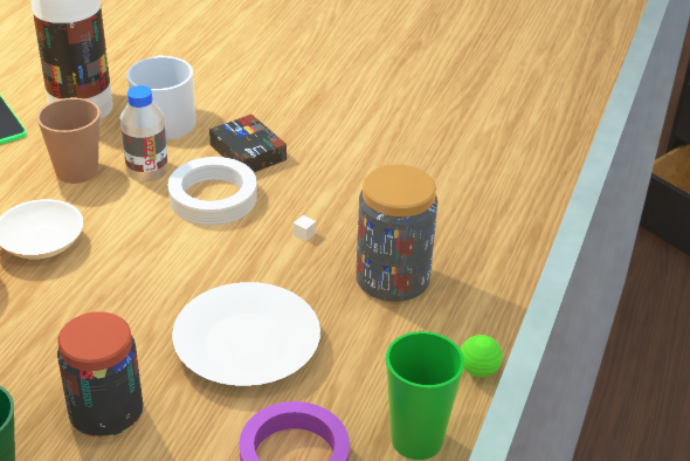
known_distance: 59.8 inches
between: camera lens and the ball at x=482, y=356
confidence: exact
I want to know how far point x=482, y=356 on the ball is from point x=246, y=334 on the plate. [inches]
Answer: roughly 13.3 inches
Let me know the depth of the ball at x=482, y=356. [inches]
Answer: 59.8 inches
